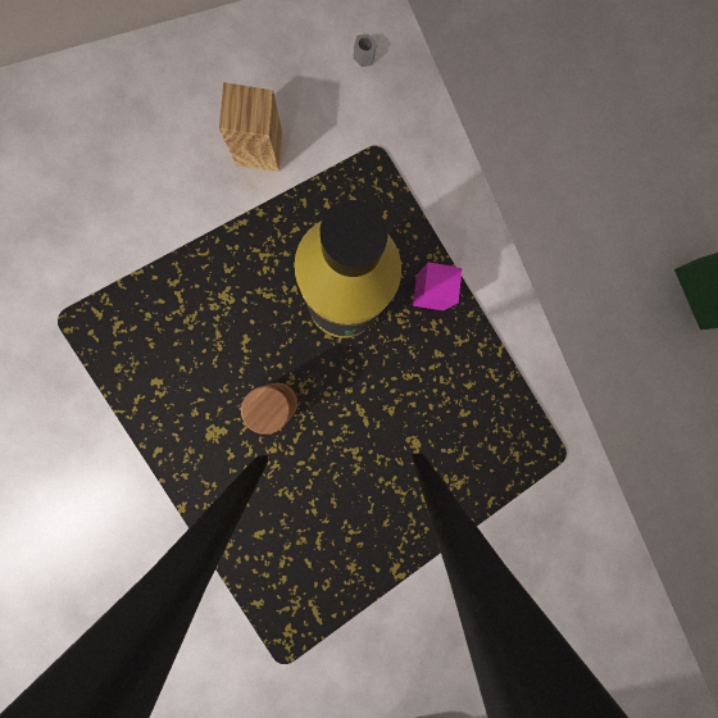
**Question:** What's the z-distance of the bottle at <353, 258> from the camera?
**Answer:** 4.5 inches

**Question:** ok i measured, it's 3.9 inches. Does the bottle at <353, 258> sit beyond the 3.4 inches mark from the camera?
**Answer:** yes

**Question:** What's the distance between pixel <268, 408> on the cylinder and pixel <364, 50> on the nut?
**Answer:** 11.9 inches

